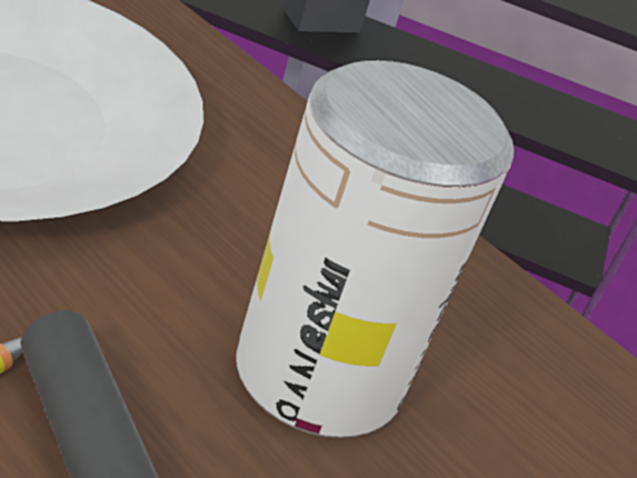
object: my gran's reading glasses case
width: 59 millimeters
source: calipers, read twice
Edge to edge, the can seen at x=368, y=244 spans 64 millimeters.
